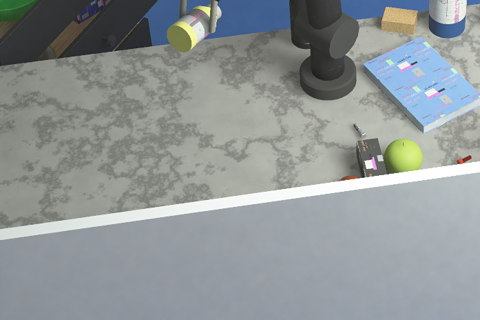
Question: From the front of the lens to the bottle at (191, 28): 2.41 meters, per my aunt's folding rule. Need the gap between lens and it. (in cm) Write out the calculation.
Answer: Distance from the camera = 241.0 cm (given)
Answer: 241.0 cm
